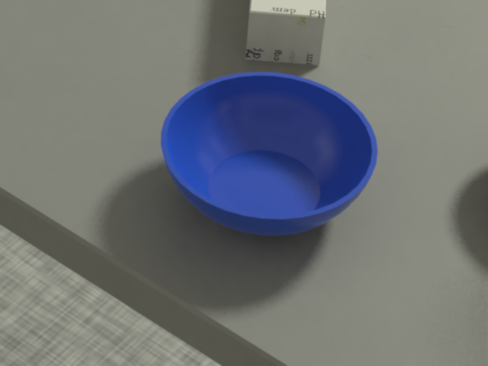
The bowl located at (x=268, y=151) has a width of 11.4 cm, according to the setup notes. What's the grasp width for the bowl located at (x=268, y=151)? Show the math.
Real span = 11.4 cm, as given
Answer: 11.4 cm
